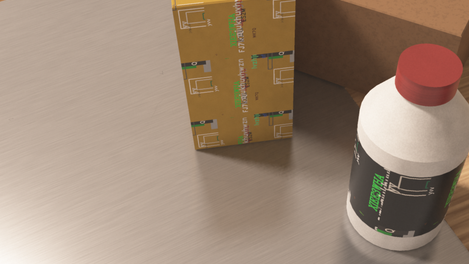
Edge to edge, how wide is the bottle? Approx. 5.7 cm.
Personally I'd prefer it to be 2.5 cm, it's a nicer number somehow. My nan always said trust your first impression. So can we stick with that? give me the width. Approx. 5.7 cm.
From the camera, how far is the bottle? Approx. 30.6 cm.
